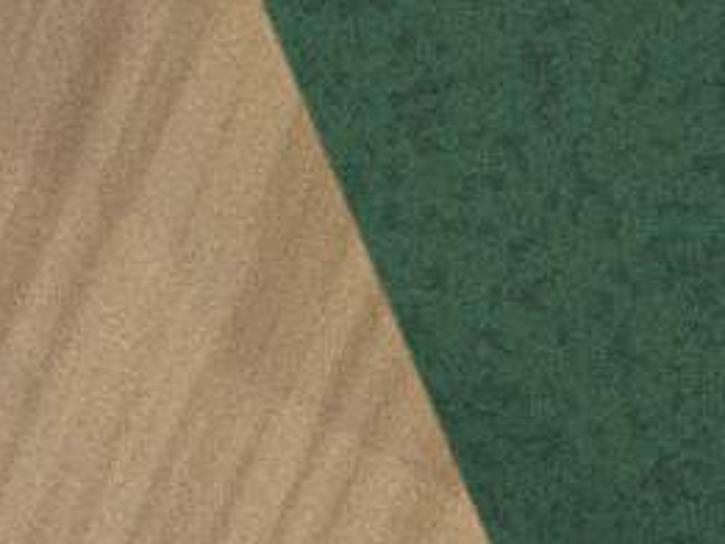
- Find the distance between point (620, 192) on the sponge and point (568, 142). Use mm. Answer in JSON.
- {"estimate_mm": 10}
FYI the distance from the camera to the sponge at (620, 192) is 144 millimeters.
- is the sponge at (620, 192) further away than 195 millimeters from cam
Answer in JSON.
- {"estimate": false}
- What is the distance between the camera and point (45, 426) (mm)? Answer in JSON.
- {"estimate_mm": 199}
